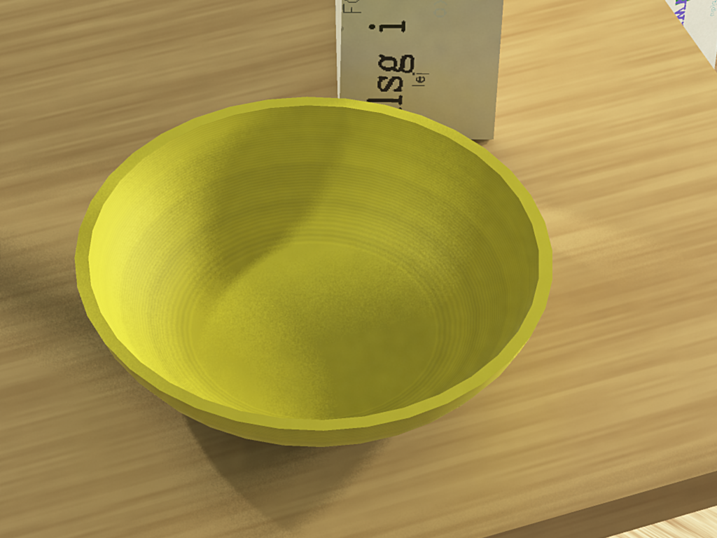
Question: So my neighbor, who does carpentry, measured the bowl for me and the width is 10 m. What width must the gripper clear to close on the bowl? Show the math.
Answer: 10 m can't be right, so I'll go by the picture.
Distance from the camera ≈ 63.3 cm
Edge pixels: (75, 271), (552, 271)
Span in the image = 552 − 75 = 477 px
Focal length ≈ 2910 px
True span = distance from the camera × span in the image ÷ focal length = 63.3 × 477 ÷ 2910 = 10.4 cm
